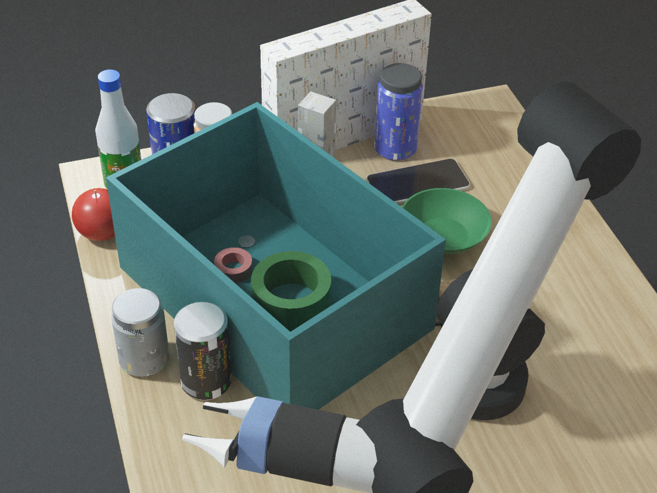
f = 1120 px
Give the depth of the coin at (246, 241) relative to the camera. Roughly 1.65 m from the viewpoint.
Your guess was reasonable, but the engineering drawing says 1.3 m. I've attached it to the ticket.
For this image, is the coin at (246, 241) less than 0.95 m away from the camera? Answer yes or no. no
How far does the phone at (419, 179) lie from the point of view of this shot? The depth is 1.38 m.
